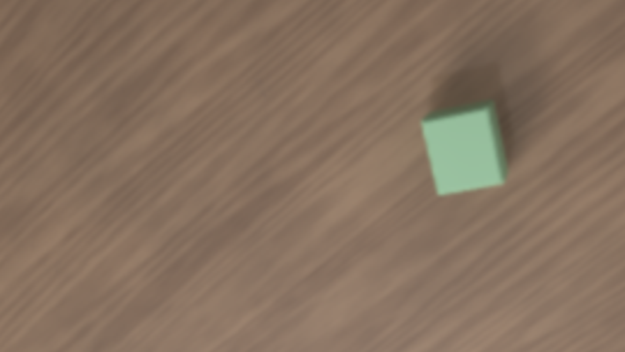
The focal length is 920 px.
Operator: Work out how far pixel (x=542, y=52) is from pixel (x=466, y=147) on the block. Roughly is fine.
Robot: Roughly 5 centimetres.
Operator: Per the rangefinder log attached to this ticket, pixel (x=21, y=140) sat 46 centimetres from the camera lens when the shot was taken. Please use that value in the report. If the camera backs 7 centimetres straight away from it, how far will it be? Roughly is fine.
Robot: It works out to 53 centimetres.
